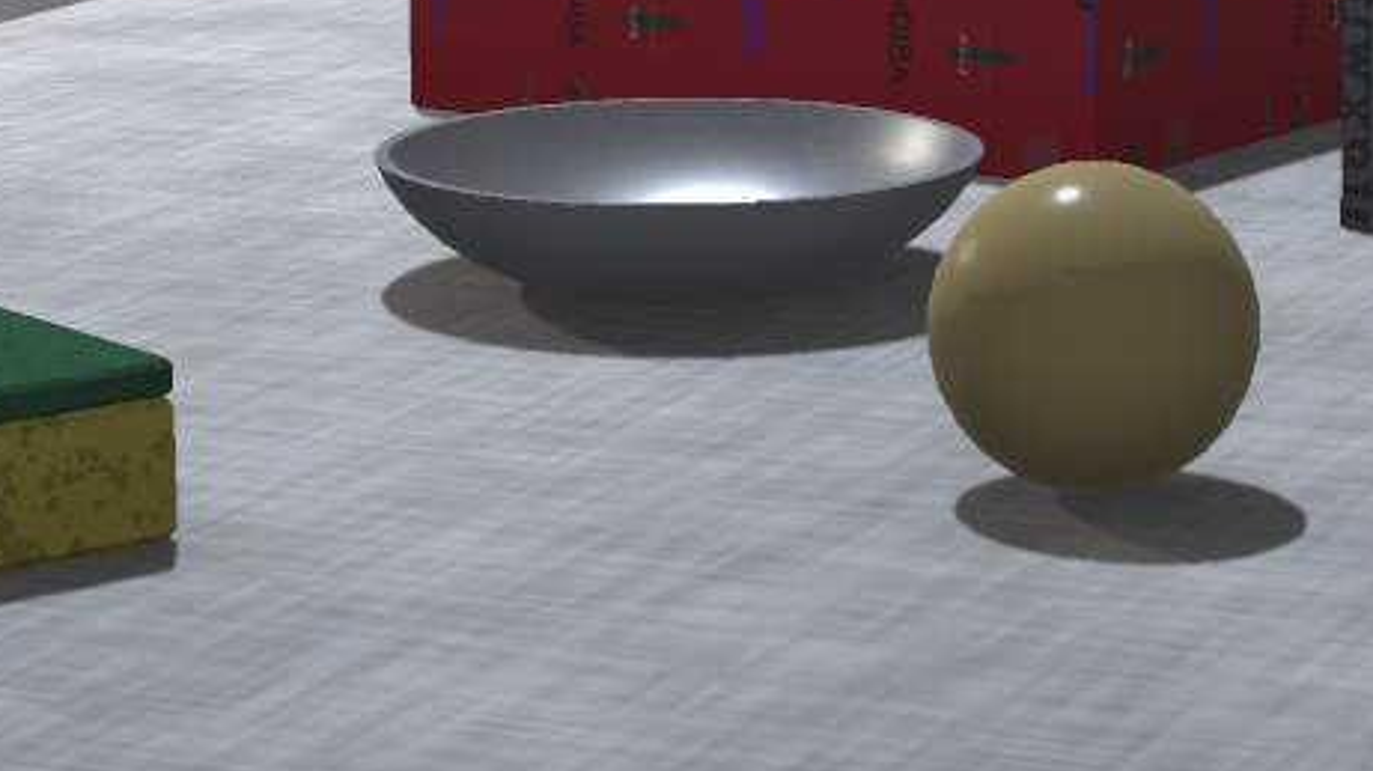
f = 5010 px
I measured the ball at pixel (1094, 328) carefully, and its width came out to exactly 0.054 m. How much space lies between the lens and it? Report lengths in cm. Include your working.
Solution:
Real size ≈ 5.4 cm (your figure)
Edge pixels: (927, 327), (1258, 327)
Apparent size = 1258 − 927 = 331 px
Distance = focal length × real size / apparent size = 5010 × 5.4 / 331 = 81.7 cm
